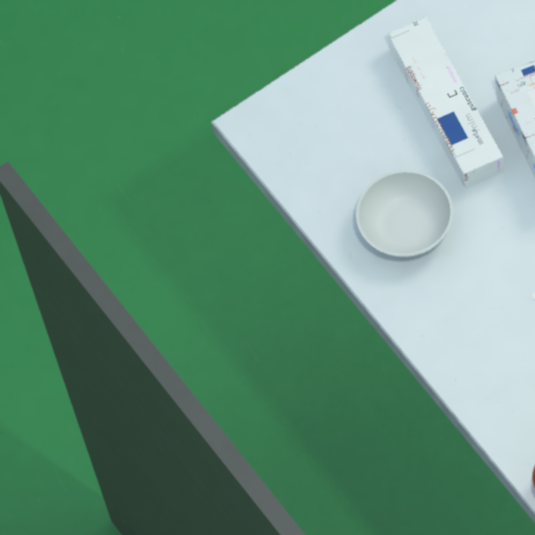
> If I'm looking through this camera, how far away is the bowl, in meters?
The range from the camera to the bowl is 4.4 m.
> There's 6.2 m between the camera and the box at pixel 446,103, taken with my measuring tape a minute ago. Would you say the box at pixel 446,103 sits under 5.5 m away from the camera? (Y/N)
N
